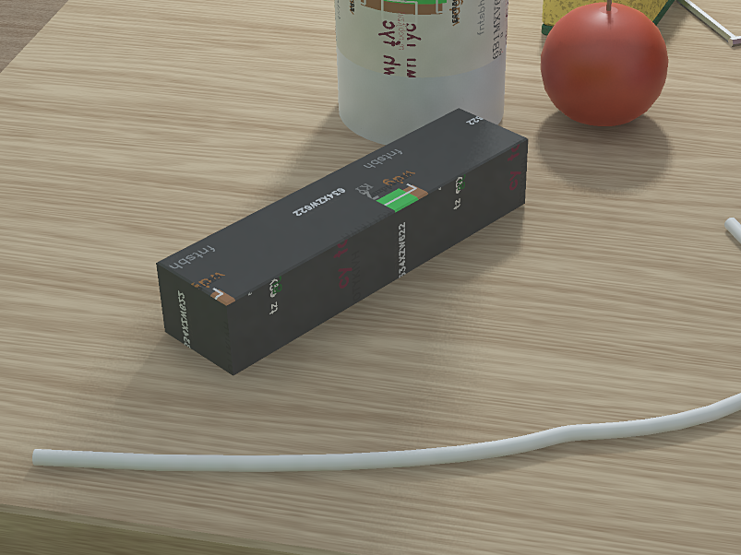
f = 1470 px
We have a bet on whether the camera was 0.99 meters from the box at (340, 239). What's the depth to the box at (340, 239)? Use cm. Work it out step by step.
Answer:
Real size ≈ 5.6 cm
Edge pixels: (317, 179), (375, 290)
Size in the image = √((375 - 317)² + (290 - 179)²) = 125 px
Depth = focal length · real size / size in the image = 1470 · 5.6 / 125 = 65.9 cm
